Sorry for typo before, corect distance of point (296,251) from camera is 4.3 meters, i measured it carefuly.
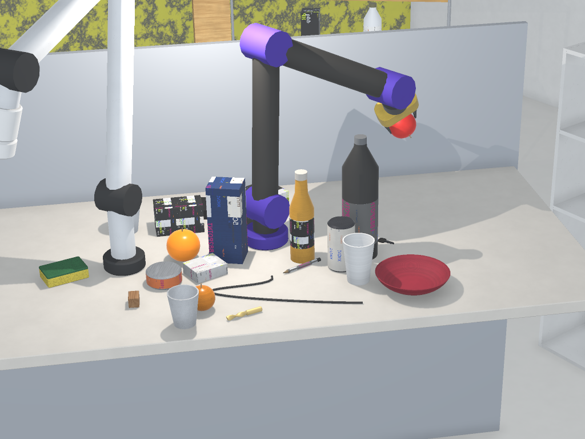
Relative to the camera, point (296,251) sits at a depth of 4.3 meters.
